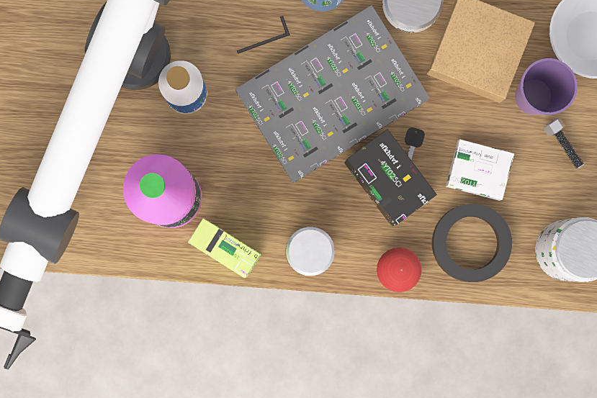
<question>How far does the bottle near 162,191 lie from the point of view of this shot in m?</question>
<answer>1.65 meters.</answer>
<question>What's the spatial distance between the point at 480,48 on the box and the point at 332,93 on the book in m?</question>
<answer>0.22 meters.</answer>
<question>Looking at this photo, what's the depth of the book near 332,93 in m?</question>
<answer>1.95 meters.</answer>
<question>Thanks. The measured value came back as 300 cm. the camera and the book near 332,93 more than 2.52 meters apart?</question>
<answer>Yes.</answer>
